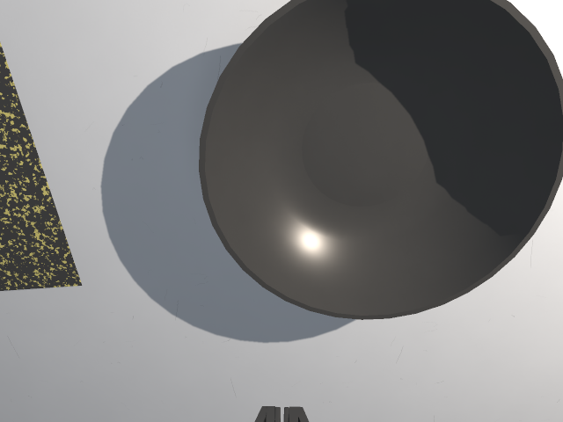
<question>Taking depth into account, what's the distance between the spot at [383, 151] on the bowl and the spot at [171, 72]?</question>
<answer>0.126 m</answer>
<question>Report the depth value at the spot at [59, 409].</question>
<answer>0.348 m</answer>
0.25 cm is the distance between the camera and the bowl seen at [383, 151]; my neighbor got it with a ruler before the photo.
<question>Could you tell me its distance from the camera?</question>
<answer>That 0.25 cm doesn't fit this picture. I'd estimate 0.25 m.</answer>
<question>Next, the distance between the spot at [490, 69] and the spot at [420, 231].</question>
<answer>0.097 m</answer>
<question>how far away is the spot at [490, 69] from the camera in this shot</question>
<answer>0.212 m</answer>
